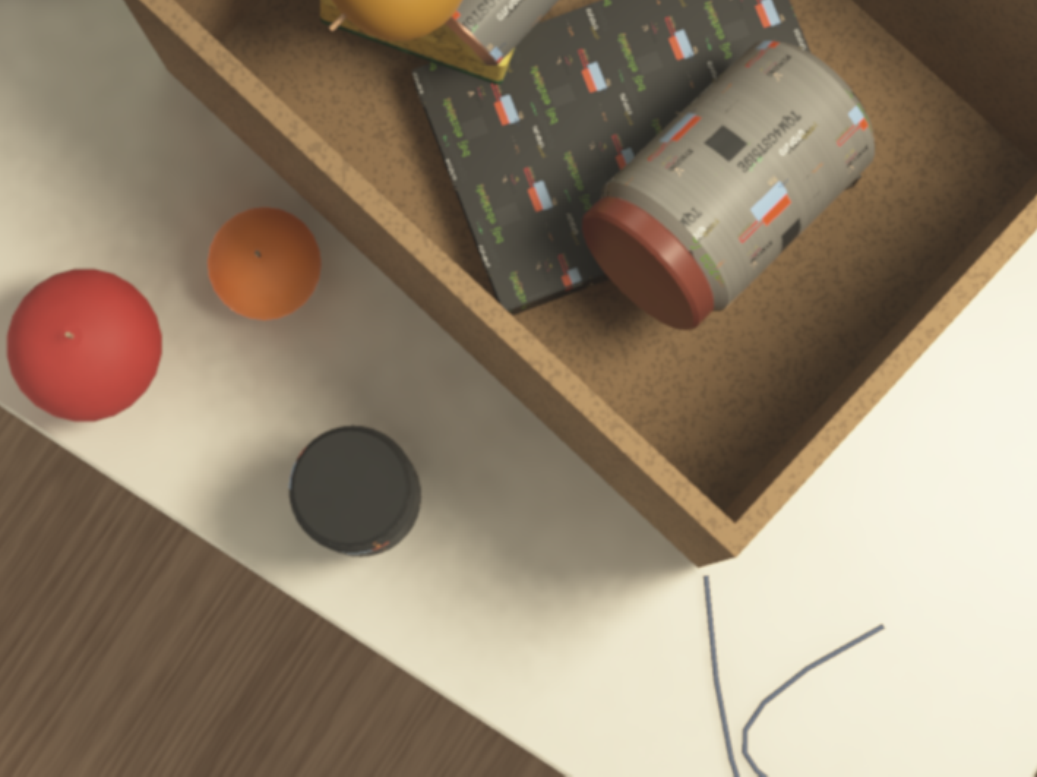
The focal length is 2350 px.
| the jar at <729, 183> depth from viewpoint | 116 centimetres |
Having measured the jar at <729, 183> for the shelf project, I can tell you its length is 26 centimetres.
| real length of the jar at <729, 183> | 26 centimetres |
